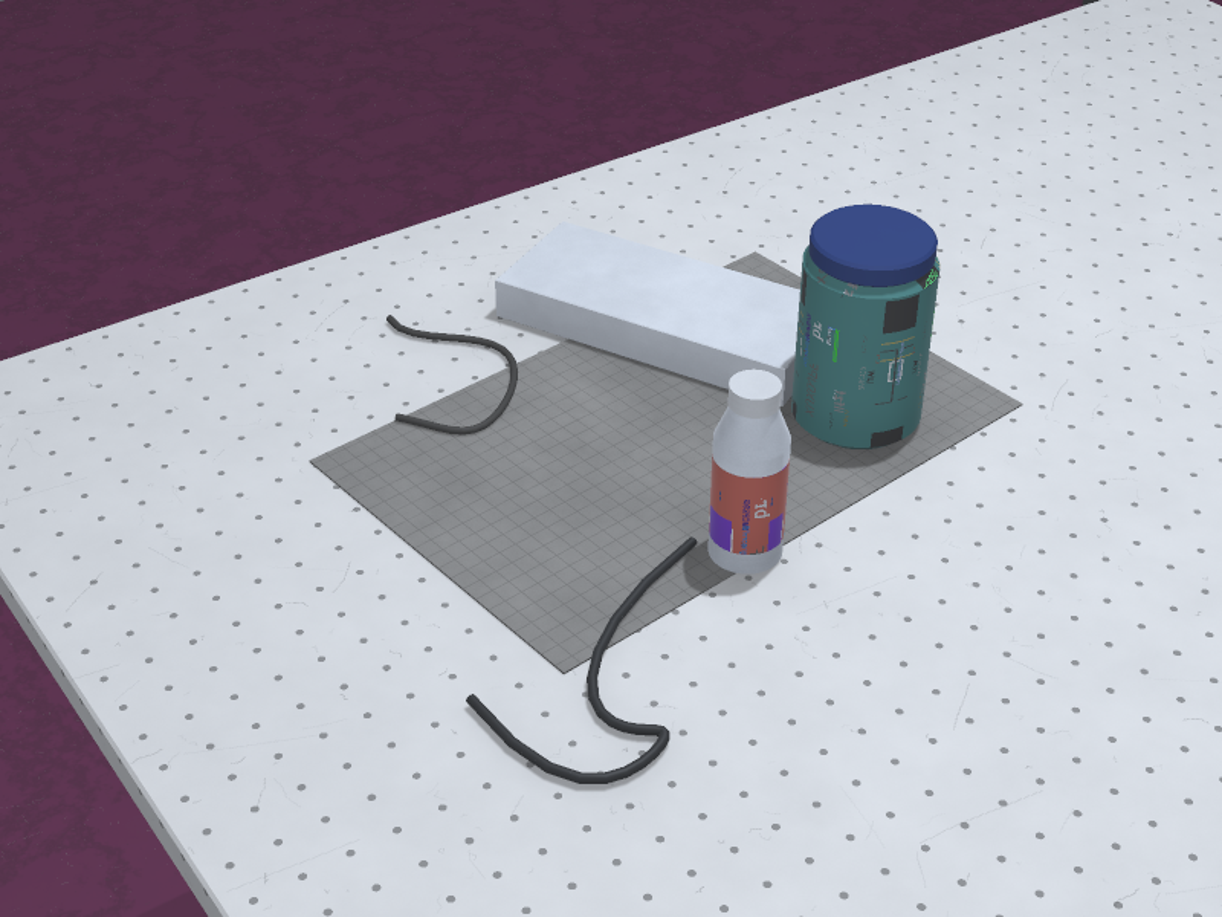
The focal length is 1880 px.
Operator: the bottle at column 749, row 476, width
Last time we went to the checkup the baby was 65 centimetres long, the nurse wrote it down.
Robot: 4 centimetres.
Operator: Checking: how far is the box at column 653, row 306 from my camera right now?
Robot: 130 centimetres.
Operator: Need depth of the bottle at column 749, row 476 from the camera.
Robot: 108 centimetres.
